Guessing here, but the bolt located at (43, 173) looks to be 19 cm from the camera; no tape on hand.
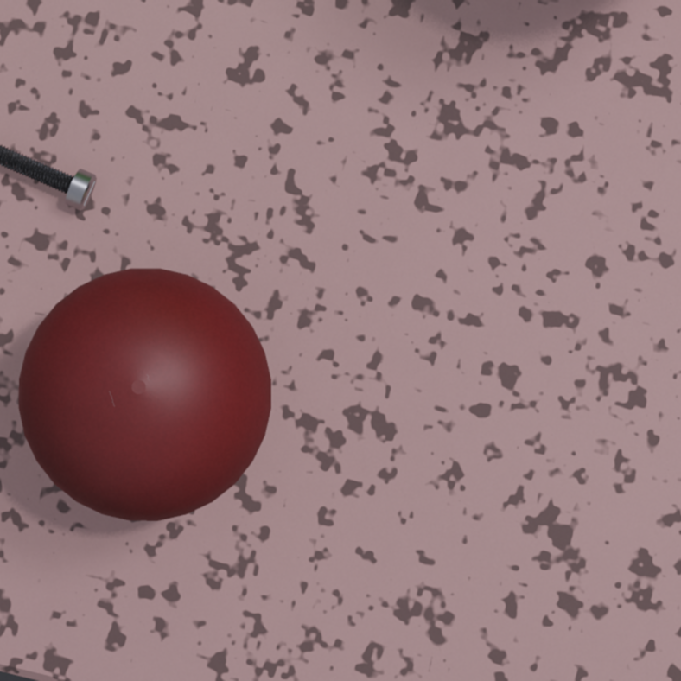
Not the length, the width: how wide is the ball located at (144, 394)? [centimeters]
Around 5.4 cm
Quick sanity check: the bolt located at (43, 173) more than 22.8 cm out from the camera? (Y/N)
Y
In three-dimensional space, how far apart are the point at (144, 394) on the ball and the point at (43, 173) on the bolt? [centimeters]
Around 8 cm
